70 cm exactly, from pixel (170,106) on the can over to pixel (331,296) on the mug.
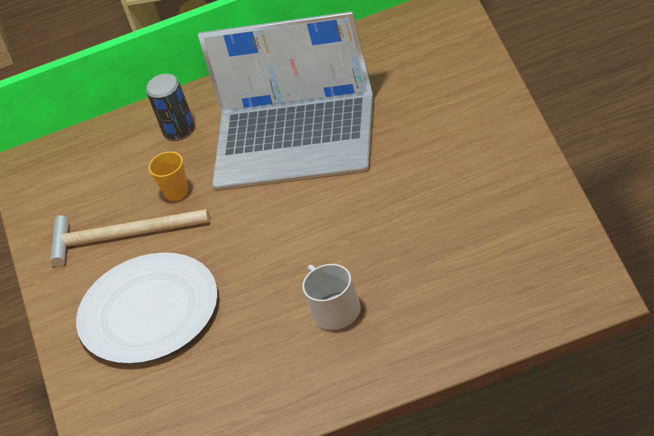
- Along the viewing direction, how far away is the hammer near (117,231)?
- The depth is 544 cm.
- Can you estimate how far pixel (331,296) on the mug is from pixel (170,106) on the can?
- Straight line: 70 cm.
